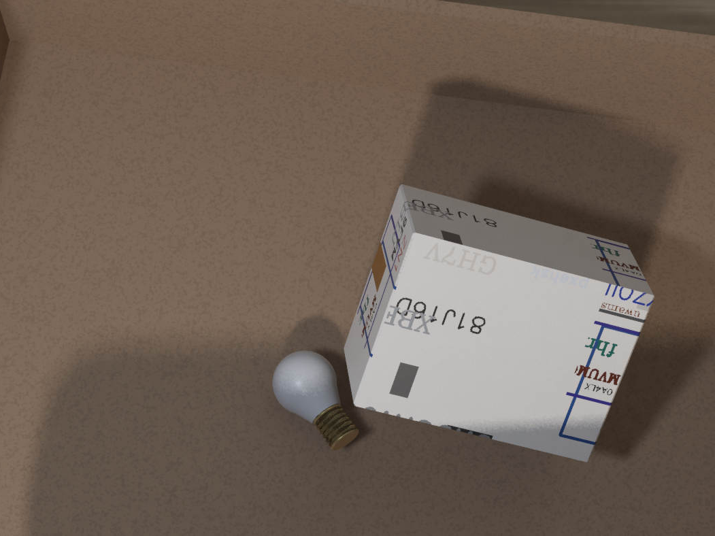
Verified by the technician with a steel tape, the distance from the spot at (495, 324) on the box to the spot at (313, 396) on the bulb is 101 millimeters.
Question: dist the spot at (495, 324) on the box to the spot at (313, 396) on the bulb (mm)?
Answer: It's 101 millimeters.

